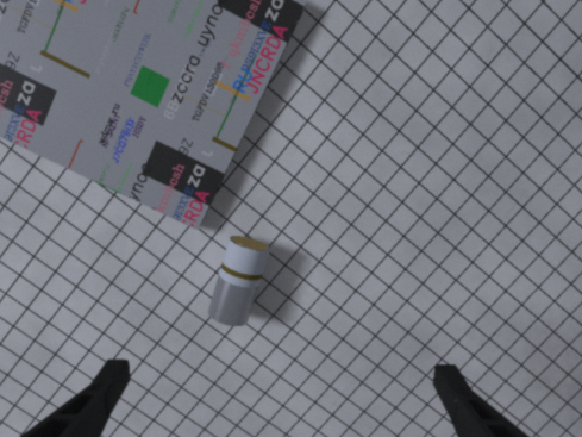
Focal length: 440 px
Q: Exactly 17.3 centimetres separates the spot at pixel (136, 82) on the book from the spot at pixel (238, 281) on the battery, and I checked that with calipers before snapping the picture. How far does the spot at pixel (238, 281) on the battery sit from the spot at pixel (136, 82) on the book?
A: 17.3 centimetres
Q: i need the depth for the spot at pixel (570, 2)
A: approximately 35 centimetres
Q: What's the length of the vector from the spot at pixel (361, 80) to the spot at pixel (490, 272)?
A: approximately 20.5 centimetres
